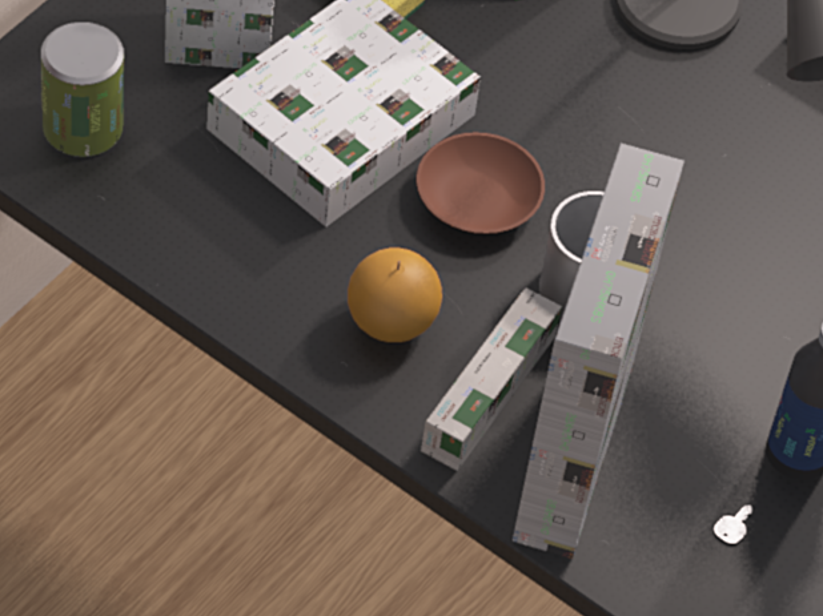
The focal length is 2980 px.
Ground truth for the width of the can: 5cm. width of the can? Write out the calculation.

Physical size = 5.0 cm (your figure)
So the width is 5.0 cm.
